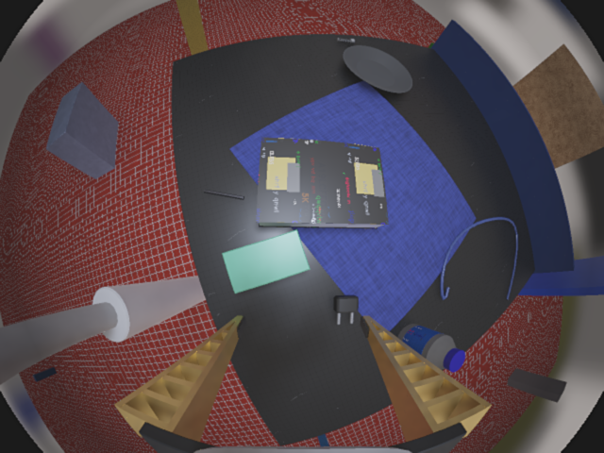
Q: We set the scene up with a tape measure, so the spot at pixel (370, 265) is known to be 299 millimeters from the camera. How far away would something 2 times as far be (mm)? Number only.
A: 598
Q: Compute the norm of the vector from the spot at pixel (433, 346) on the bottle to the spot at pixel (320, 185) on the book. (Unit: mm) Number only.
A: 262
